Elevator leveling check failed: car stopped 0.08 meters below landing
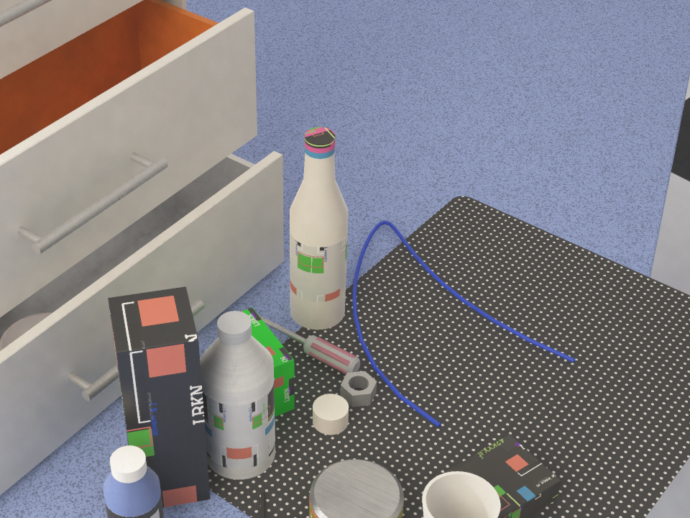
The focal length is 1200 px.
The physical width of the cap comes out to 0.03 meters.
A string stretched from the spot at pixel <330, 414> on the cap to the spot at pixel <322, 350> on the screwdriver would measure 0.09 meters.
